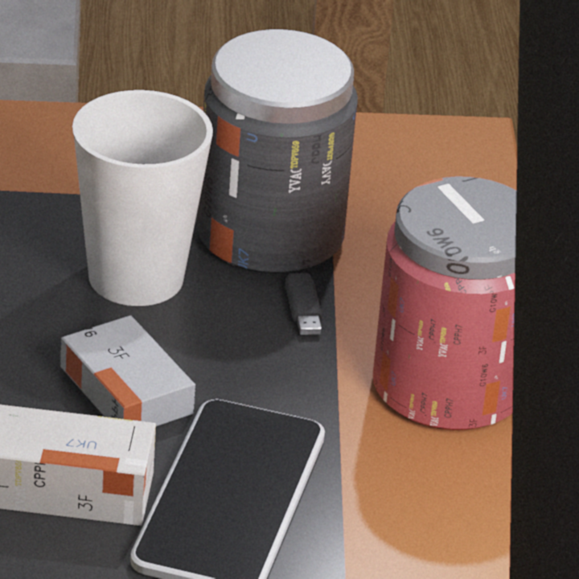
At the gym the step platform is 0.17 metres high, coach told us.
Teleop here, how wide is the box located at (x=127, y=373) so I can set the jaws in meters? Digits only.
0.05

